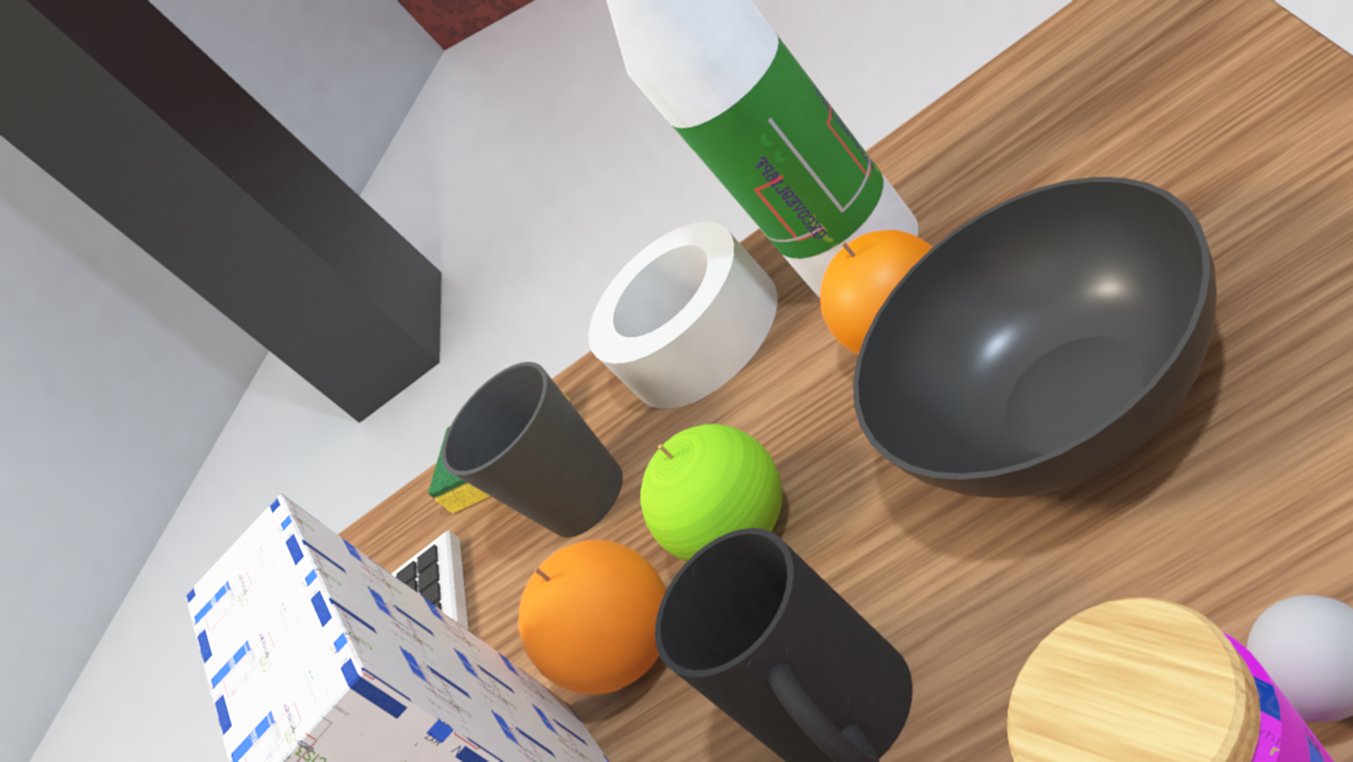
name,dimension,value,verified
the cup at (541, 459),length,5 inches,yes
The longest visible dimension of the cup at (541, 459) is 5 inches.
